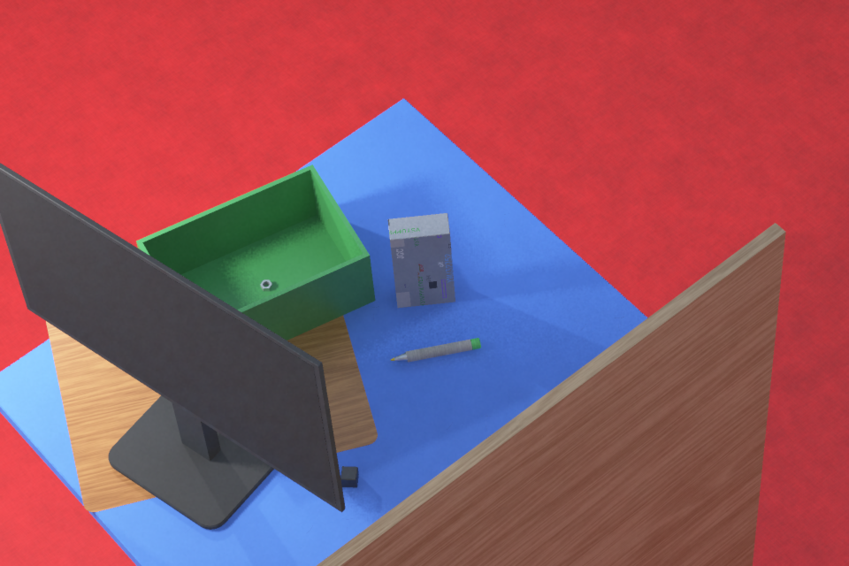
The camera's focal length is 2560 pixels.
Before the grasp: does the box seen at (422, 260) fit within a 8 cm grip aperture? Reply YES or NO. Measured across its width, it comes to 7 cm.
YES
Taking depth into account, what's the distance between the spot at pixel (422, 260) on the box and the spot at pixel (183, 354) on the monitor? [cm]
38
